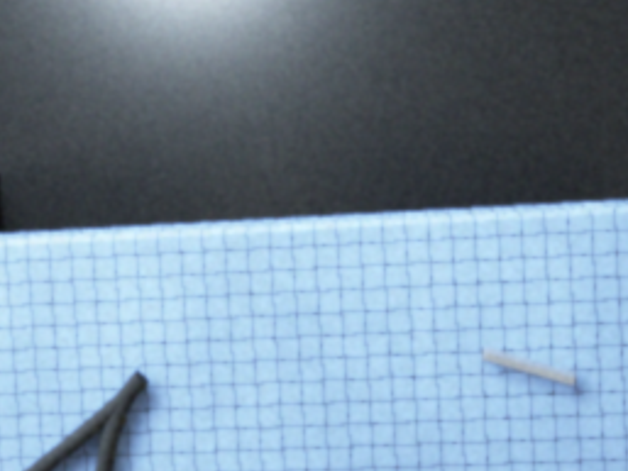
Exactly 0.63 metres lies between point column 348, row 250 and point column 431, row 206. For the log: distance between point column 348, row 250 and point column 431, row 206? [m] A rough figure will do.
0.63 metres
